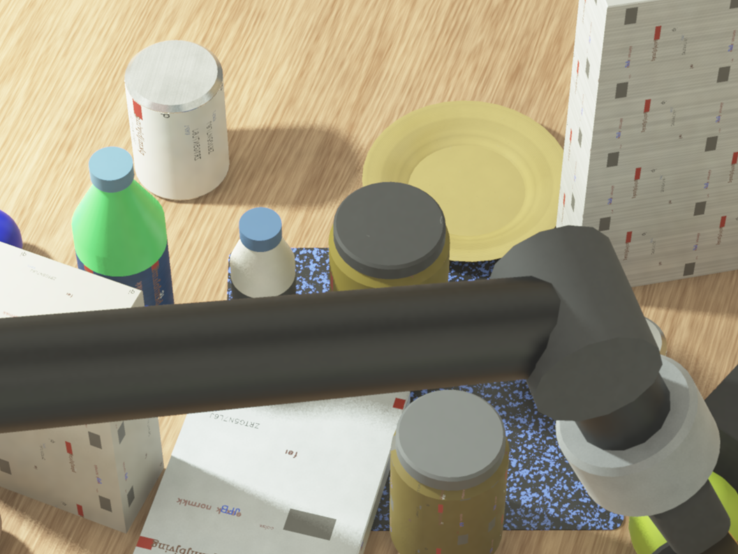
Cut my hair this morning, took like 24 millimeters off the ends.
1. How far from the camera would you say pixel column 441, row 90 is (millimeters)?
1908 millimeters
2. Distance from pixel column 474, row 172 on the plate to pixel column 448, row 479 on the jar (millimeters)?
380 millimeters
